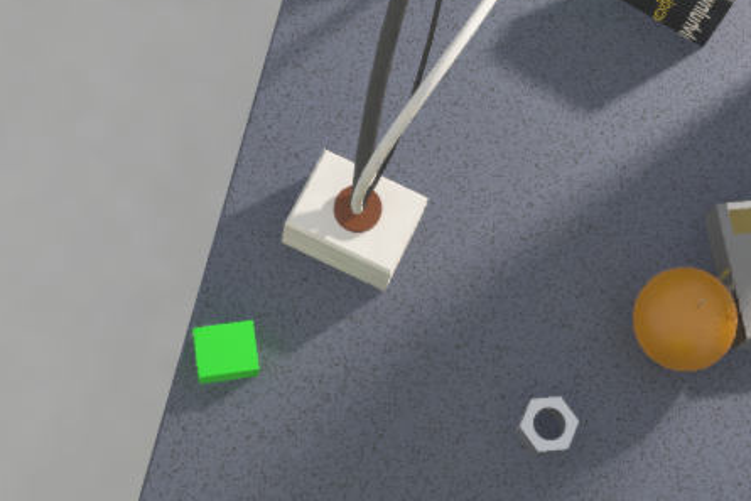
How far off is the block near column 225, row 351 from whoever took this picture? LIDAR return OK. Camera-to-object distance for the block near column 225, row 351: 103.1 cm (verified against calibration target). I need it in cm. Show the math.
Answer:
Depth: about 103.1 cm (given)
No estimate is needed, so the answer is 103.1 cm.
